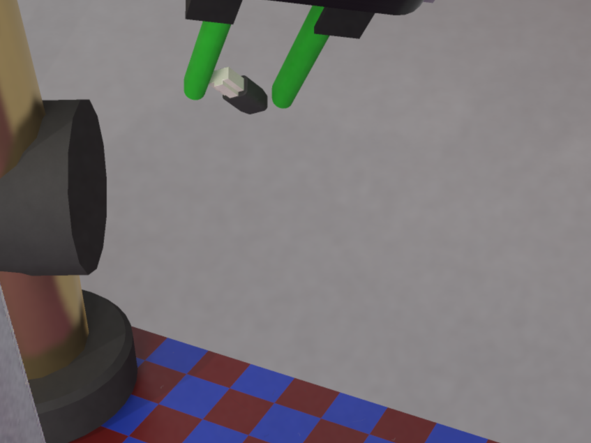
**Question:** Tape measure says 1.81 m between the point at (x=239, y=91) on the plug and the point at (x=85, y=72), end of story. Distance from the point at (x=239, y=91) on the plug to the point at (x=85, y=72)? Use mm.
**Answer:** Straight line: 1810 mm.

